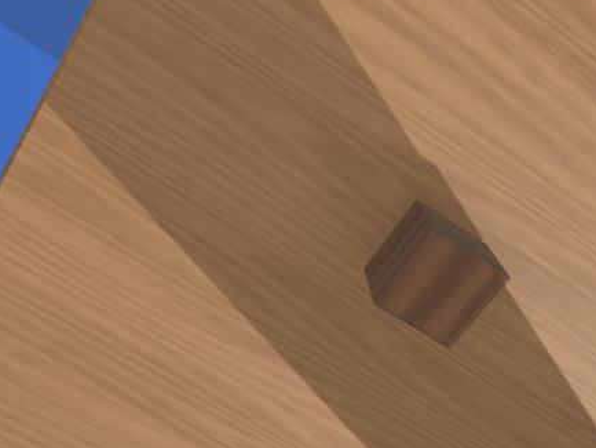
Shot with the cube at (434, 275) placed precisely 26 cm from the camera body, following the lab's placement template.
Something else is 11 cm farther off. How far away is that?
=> 37 cm
